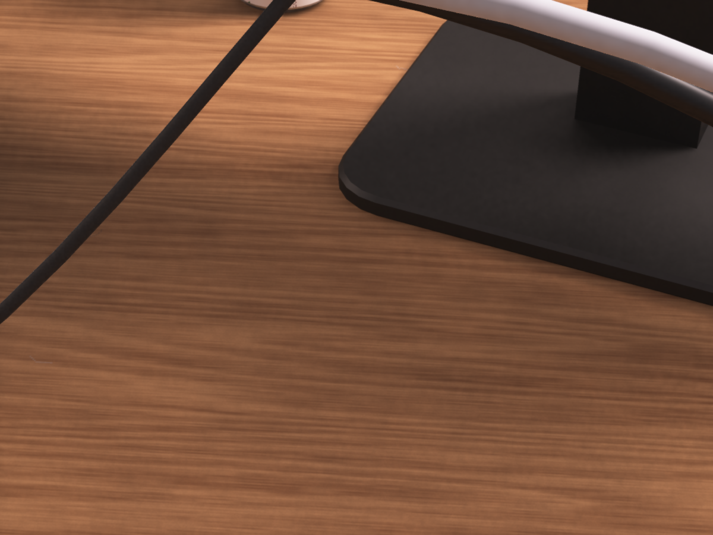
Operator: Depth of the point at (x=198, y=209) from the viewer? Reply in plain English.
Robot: Relative to the camera, the point at (x=198, y=209) sits at a depth of 73 cm.
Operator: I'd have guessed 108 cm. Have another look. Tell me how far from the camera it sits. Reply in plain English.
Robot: The depth of the point at (x=198, y=209) is 73 cm.
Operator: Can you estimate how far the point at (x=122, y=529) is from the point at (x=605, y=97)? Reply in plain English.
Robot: Measured point to point, the point at (x=605, y=97) and the point at (x=122, y=529) are 30 cm apart.
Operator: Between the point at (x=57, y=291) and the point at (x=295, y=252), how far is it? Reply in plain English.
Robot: The direct distance between the point at (x=295, y=252) and the point at (x=57, y=291) works out to 10 cm.
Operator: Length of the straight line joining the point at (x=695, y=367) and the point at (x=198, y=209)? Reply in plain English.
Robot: The segment joining the point at (x=695, y=367) and the point at (x=198, y=209) has a length of 21 cm.
